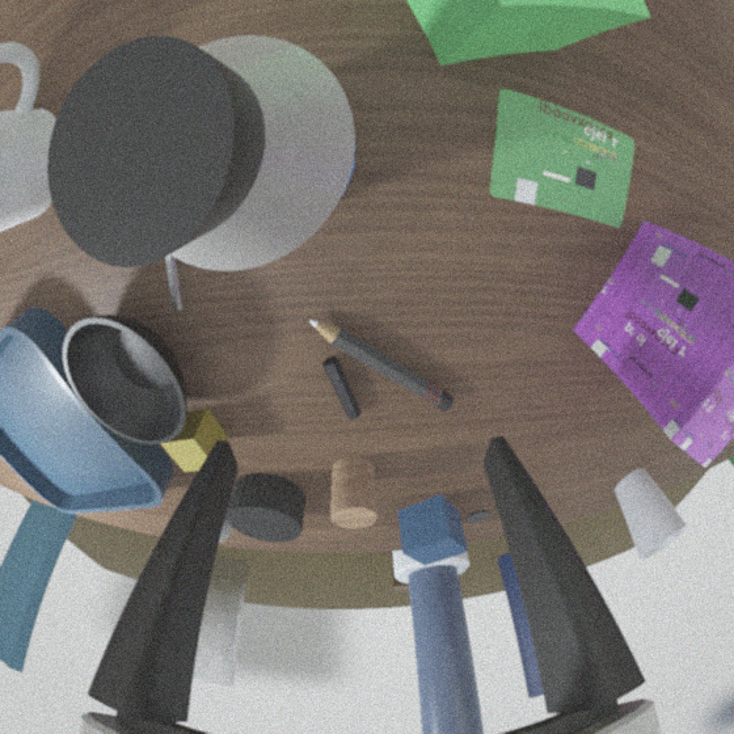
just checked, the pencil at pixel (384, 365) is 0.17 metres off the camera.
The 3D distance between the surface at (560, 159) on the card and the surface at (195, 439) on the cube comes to 0.25 metres.
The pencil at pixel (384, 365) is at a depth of 0.17 metres.
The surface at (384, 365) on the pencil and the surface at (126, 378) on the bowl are 0.17 metres apart.
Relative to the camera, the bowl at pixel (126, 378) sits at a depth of 0.18 metres.
